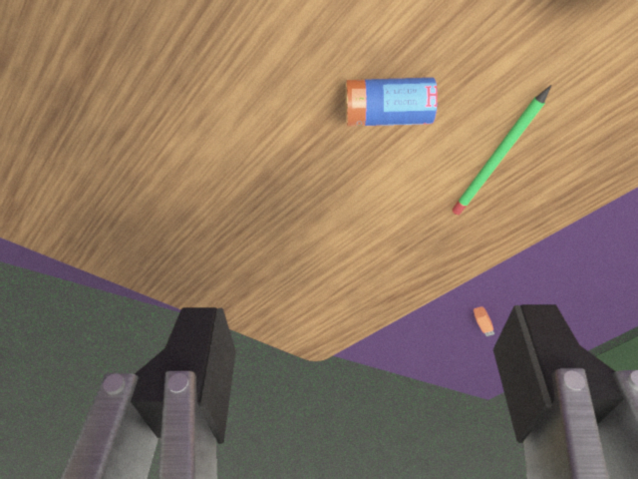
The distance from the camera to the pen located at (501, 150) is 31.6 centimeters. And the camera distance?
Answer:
31.6 centimeters.
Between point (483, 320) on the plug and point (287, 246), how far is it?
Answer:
20.6 centimeters.
